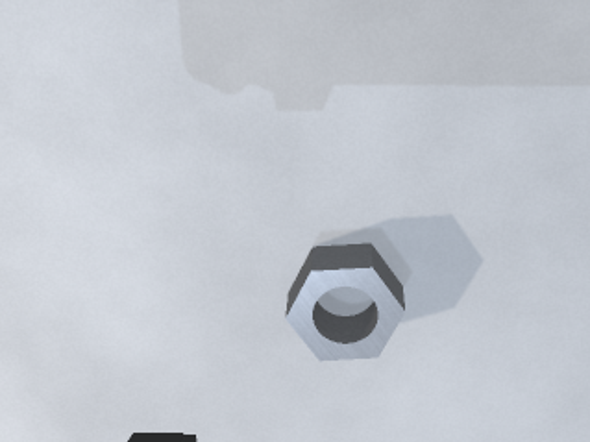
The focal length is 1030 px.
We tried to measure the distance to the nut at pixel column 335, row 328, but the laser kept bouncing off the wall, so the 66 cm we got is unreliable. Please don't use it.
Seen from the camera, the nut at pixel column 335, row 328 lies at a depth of 26.2 cm.
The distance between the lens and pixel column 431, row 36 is 23.6 cm.
